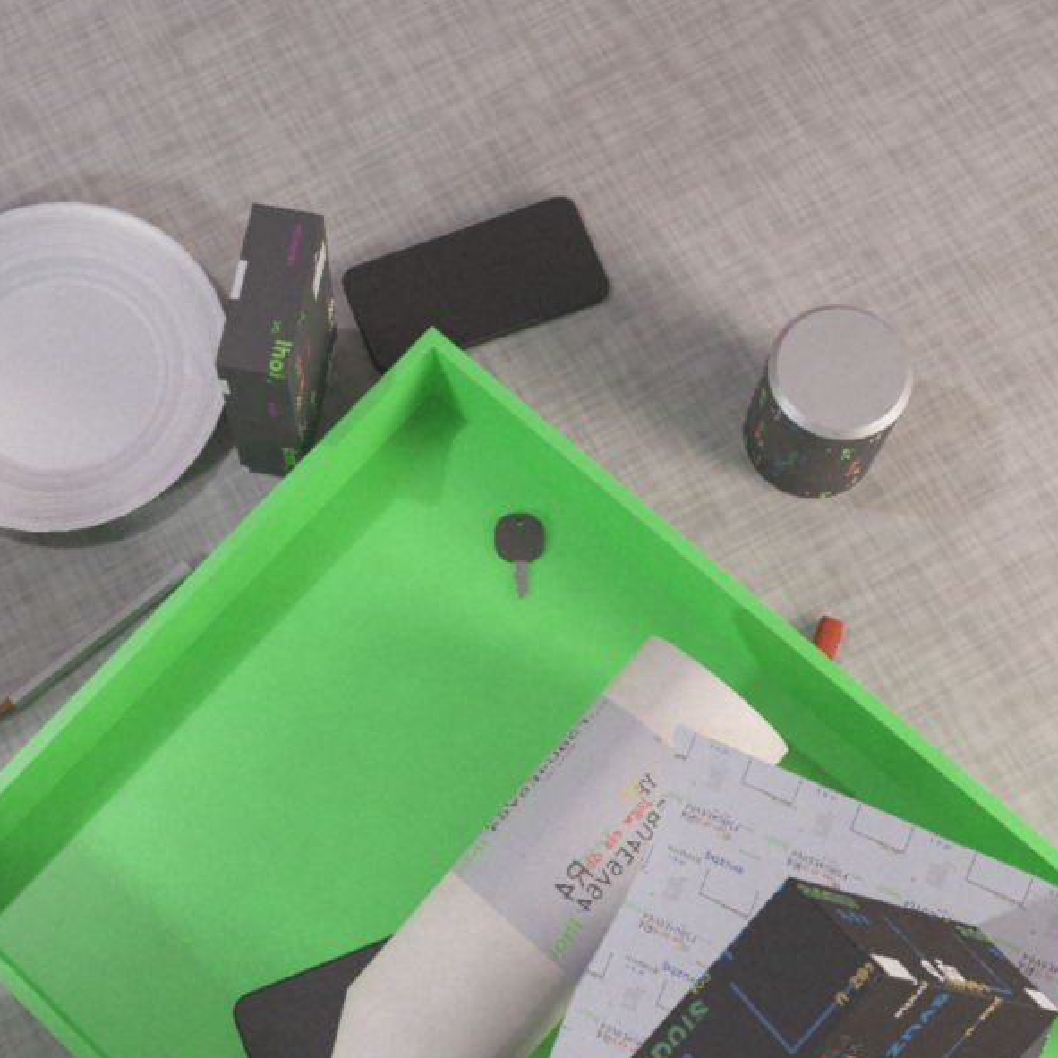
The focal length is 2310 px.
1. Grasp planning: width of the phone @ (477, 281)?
My estimate is 68mm.
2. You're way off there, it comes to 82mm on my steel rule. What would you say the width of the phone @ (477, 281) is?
82mm wide.
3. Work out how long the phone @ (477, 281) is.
171mm end to end.
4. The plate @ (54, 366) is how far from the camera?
The depth is 1600mm.
